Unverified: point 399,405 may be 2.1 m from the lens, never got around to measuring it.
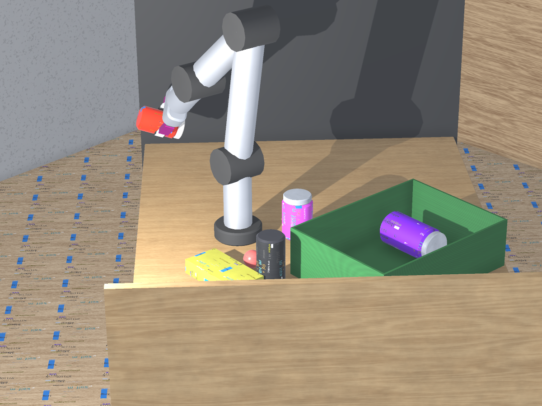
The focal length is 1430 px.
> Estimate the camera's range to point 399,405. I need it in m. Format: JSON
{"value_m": 2.7}
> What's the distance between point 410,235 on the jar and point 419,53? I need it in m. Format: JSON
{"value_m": 0.76}
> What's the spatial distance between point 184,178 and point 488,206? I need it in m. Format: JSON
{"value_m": 2.24}
